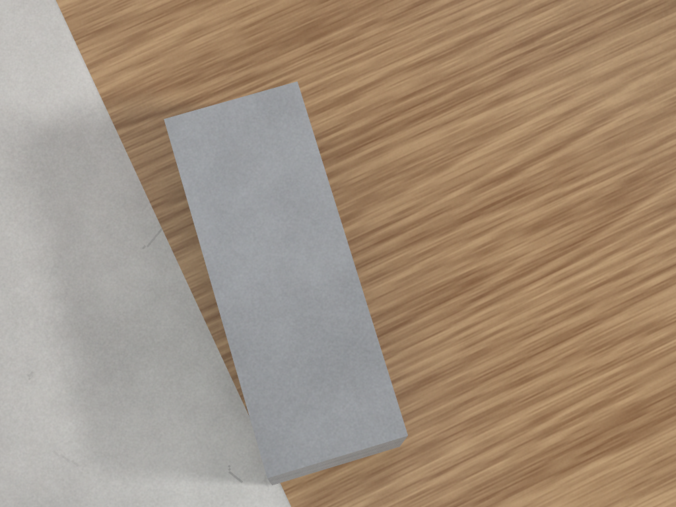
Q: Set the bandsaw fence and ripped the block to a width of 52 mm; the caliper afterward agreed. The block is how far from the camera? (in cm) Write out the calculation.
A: Real span: about 5.2 cm (as stated)
Edge pixels: (216, 302), (353, 263)
Apparent span = sqrt((353 - 216)^2 + (302 - 263)^2) = 142 px
Focal length: about 1320 px
Depth = focal length * real span / apparent span = 1320 * 5.2 / 142 = 48.3 cm
